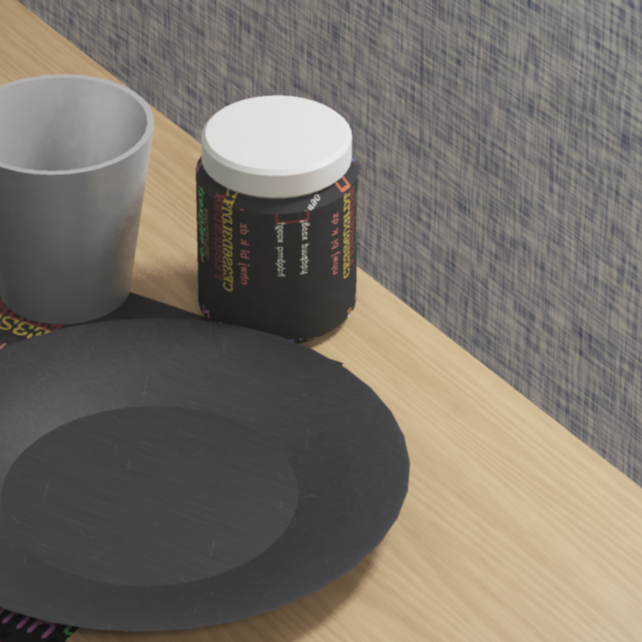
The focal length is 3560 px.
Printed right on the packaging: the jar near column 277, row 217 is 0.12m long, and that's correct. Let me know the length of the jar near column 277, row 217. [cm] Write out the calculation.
Actual size: about 12.0 cm (from the question)
So the length is 12.0 cm.
